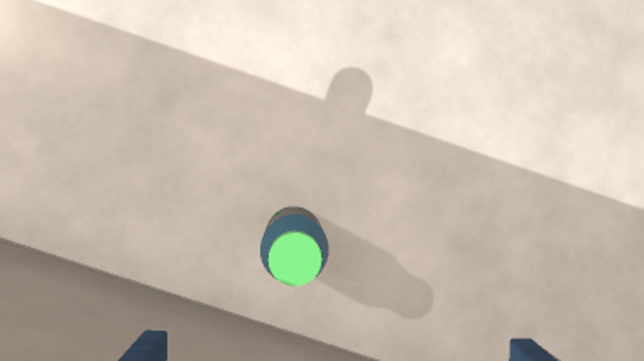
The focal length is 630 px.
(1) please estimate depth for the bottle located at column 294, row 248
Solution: About 35.6 cm
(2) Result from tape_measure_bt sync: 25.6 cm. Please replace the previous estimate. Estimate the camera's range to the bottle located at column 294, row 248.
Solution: 25.6 cm
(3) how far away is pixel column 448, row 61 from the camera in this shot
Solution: About 35.2 cm
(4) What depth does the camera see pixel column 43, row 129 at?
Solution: About 34.2 cm
